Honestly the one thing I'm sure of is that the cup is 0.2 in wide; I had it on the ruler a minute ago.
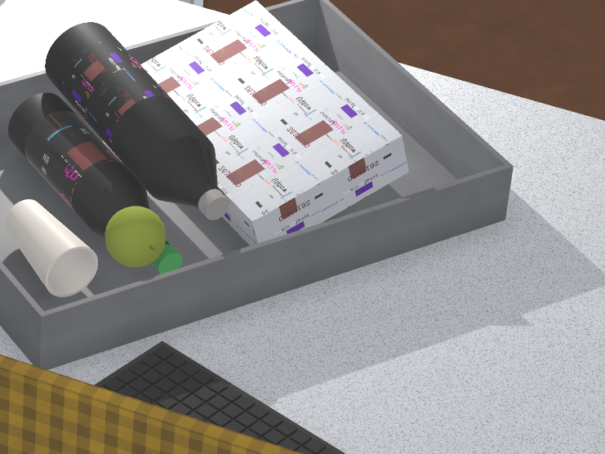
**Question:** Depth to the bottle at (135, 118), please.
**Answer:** 10.9 ft.

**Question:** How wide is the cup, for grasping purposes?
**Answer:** About 0.2 ft, going by the photo. Is 0.2 in a typo?

